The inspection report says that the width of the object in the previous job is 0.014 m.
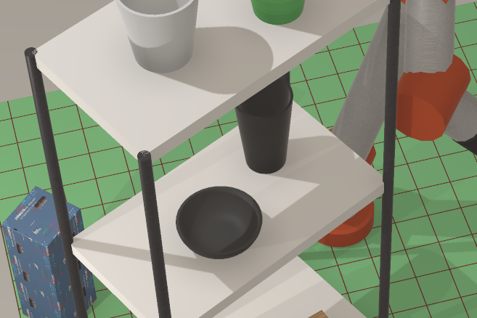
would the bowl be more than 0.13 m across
No
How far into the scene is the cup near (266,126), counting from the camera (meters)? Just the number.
1.96
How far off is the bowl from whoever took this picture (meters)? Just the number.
2
